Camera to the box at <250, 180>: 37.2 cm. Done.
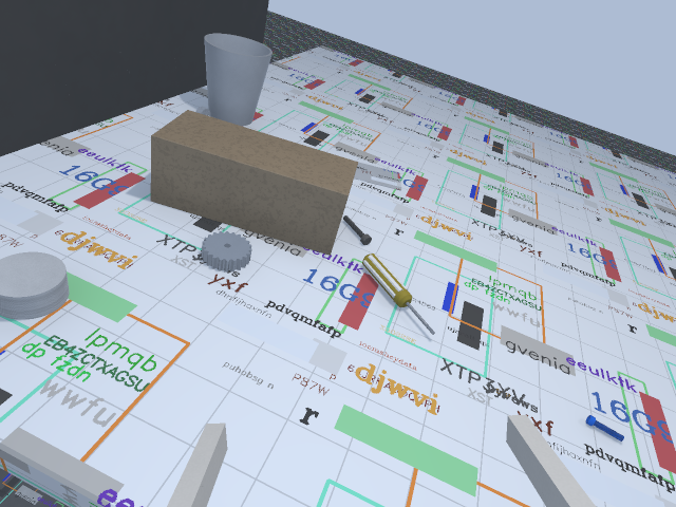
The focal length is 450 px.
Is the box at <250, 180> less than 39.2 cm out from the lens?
Yes

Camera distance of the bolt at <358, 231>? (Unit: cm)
About 43.4 cm

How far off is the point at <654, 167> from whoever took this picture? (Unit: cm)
About 91.7 cm

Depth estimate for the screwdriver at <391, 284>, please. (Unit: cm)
About 37.1 cm

